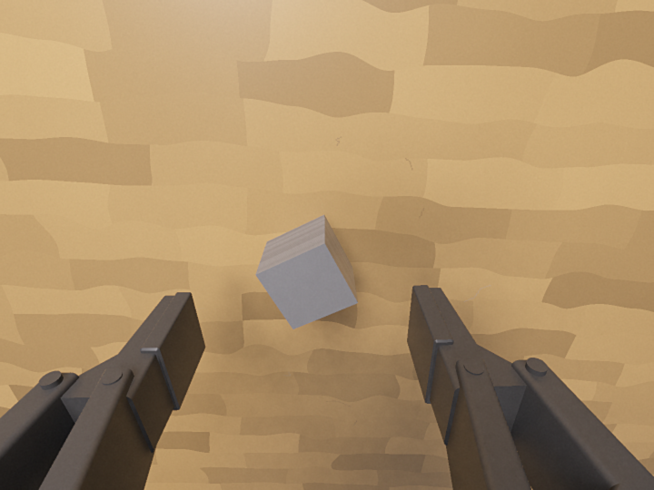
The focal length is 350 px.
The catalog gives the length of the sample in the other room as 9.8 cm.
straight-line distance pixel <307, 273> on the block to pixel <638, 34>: 13.8 cm
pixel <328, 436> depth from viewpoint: 20.5 cm
